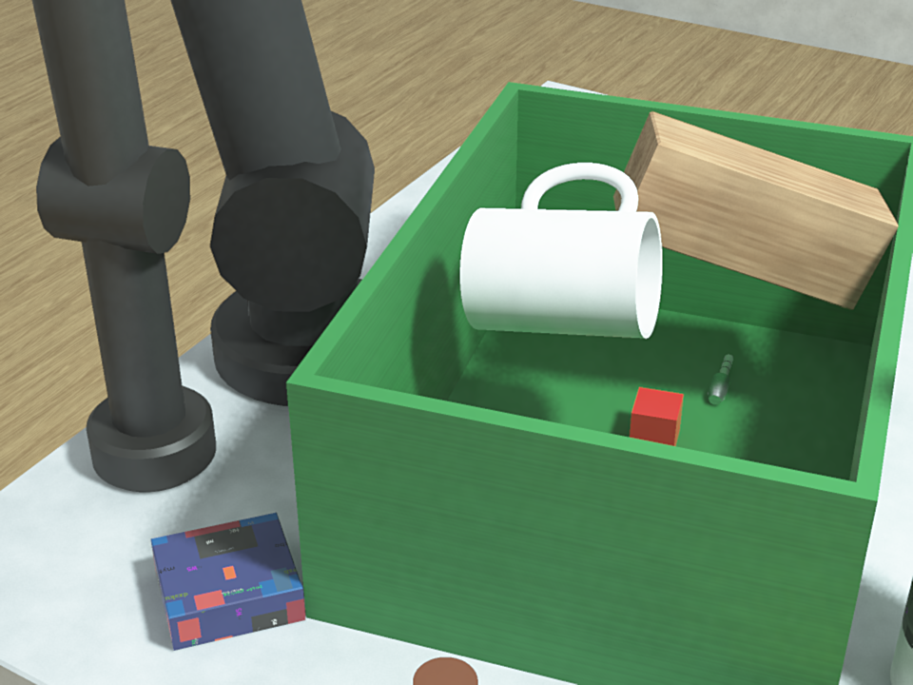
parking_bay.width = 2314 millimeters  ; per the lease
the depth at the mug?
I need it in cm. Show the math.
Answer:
Actual size ~ 12.5 cm
Edges: (463, 242), (661, 252)
Size in pixels = sqrt((661 - 463)**2 + (252 - 242)**2) = 198 px
Focal length ~ 1440 px
Distance = focal length * actual size / size in pixels = 1440 * 12.5 / 198 = 90.9 cm
